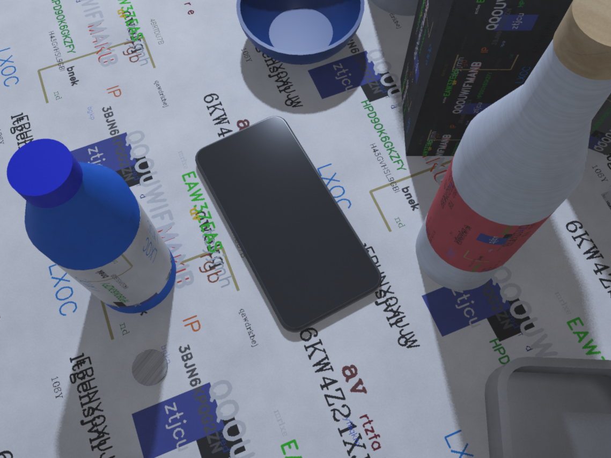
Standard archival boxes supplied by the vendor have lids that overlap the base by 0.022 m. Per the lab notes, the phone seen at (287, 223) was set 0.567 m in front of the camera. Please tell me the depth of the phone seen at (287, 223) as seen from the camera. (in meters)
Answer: The depth is 0.567 m.
